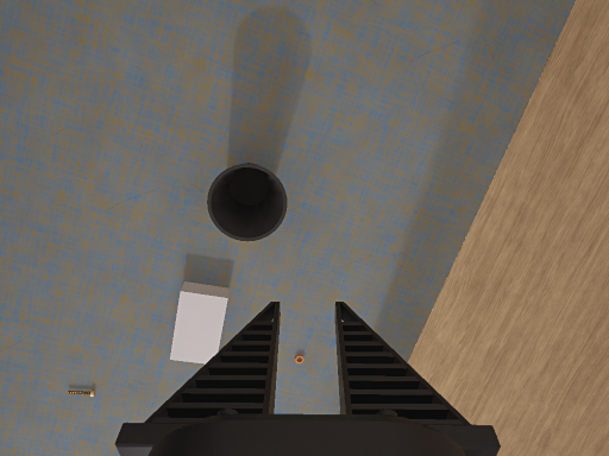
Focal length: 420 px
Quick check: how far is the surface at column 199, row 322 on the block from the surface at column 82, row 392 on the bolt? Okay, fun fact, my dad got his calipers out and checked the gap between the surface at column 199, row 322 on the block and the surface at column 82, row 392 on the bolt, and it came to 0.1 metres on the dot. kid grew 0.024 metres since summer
0.1 metres
